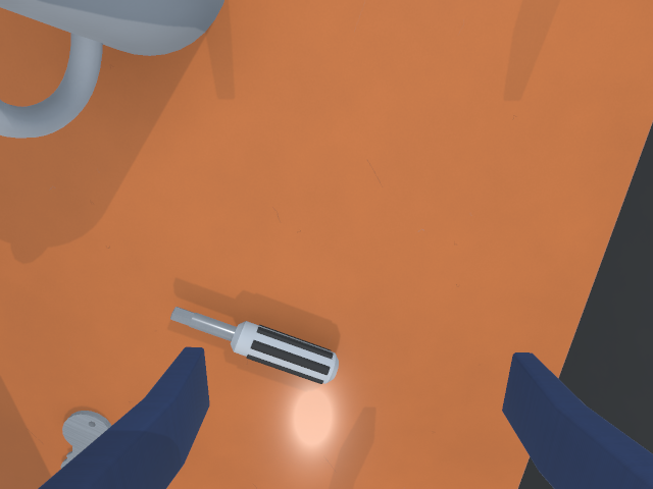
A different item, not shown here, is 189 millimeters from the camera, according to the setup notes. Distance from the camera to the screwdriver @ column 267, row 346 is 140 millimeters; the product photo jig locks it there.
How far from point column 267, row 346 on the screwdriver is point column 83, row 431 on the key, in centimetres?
10.1
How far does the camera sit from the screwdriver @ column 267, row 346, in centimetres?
14
